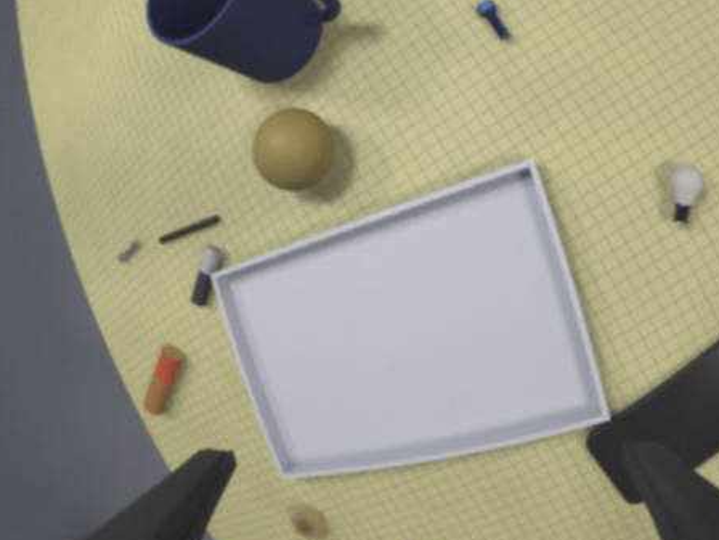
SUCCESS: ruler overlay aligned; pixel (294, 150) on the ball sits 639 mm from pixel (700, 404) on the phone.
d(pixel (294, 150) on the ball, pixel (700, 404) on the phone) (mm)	639
